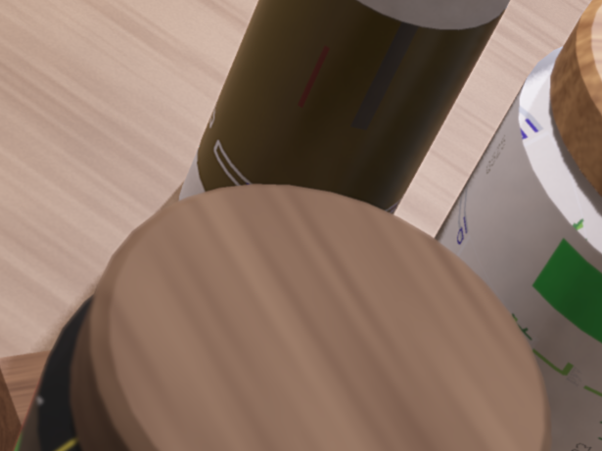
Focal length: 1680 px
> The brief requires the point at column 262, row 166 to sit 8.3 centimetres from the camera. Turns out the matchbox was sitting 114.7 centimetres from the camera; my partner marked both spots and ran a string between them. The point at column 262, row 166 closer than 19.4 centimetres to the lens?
no
